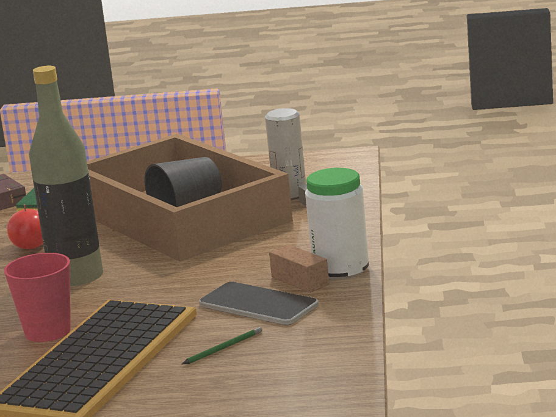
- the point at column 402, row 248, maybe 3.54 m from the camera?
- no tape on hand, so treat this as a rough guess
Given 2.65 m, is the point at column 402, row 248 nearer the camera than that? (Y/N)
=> N
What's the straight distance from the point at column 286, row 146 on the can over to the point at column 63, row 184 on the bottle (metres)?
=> 0.4 m
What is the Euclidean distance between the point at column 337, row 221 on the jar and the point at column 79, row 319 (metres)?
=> 0.36 m
